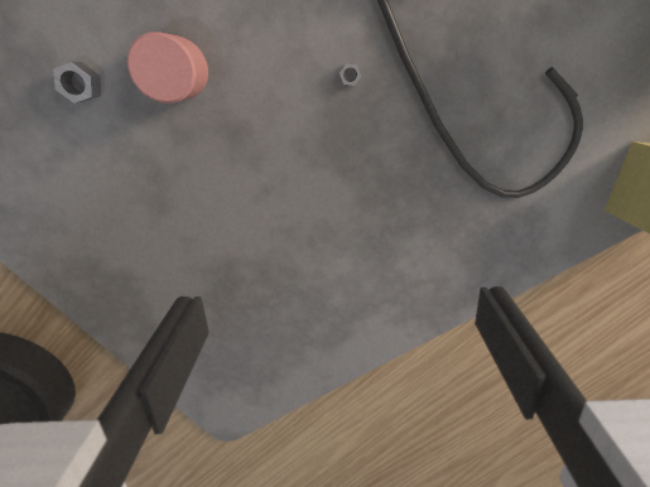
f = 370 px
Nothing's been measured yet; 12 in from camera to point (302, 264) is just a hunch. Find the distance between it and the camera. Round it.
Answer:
The camera sees point (302, 264) at a depth of 9 in.
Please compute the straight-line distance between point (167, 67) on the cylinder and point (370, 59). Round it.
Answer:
The Euclidean distance from point (167, 67) on the cylinder to point (370, 59) measures 4 in.
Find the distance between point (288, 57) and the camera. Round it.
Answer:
The camera depth at point (288, 57) is 7 in.
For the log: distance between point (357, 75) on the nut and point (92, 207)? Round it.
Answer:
The segment joining point (357, 75) on the nut and point (92, 207) has a length of 6 in.
